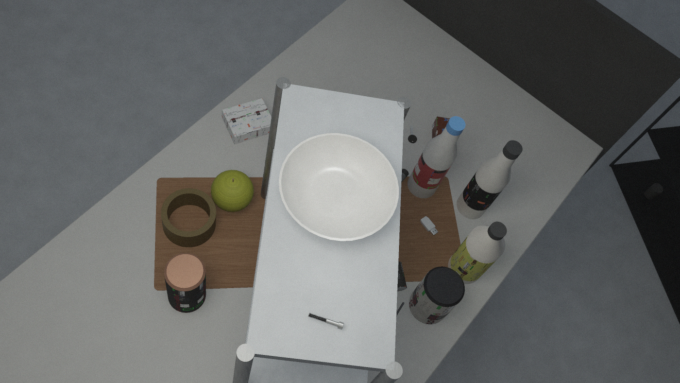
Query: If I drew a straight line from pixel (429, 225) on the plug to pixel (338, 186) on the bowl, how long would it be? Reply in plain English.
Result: From pixel (429, 225) on the plug to pixel (338, 186) on the bowl it is 17.6 in.
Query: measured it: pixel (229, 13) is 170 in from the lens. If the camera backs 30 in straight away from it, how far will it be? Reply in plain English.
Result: That would be 200 in.
